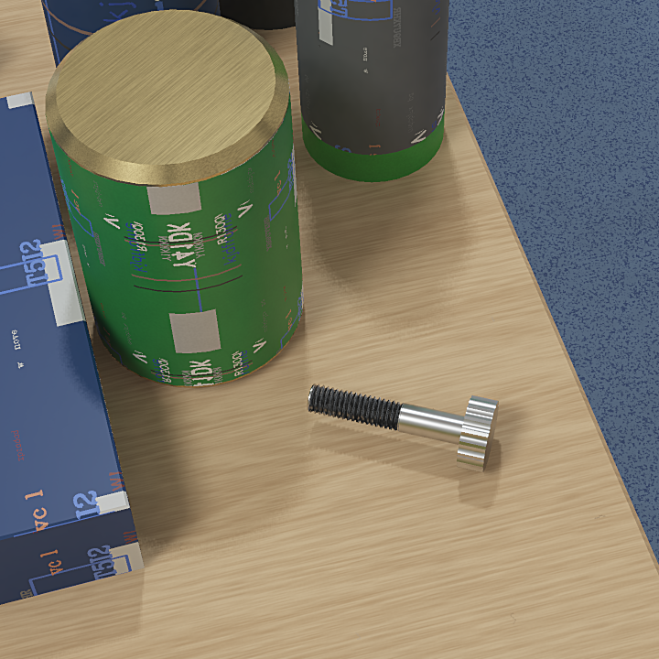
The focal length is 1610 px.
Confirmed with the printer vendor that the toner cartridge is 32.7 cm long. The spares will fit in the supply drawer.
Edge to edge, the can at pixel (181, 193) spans 7.2 cm.
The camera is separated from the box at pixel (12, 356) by 51.3 cm.
